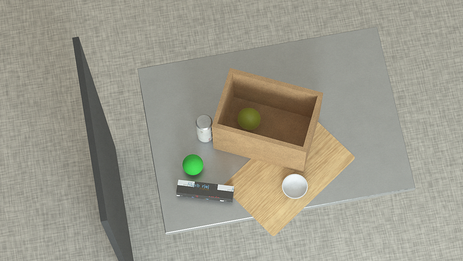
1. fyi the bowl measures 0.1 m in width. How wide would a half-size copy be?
0.05 m.
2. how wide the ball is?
0.08 m.
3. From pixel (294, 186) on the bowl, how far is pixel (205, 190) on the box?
0.36 m.
